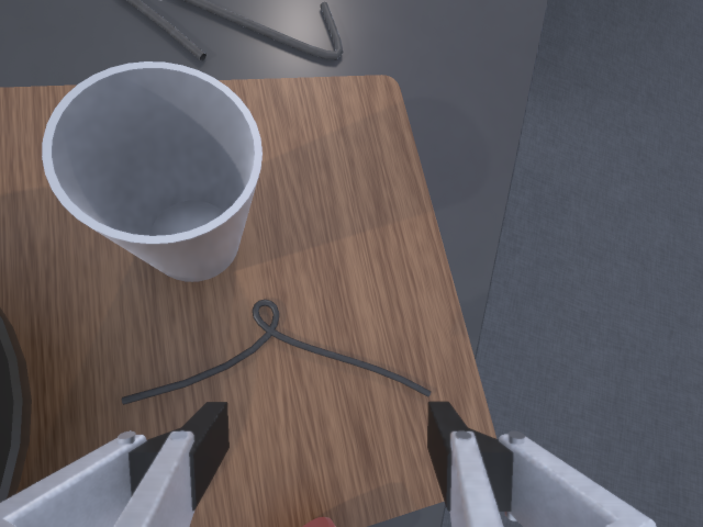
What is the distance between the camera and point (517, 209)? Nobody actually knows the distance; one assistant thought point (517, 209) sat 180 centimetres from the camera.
around 144.3 centimetres
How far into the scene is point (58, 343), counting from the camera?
around 23.2 centimetres
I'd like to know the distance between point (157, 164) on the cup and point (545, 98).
around 171.4 centimetres
